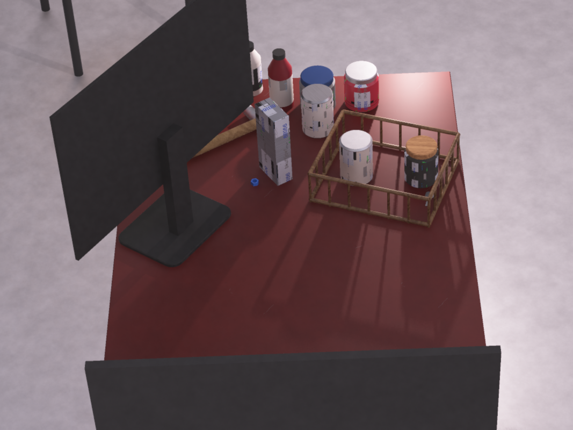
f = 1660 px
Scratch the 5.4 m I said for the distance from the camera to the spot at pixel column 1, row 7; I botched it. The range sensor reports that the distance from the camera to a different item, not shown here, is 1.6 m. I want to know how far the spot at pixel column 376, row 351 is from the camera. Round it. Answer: 3.2 m
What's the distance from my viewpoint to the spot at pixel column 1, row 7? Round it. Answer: 5.5 m
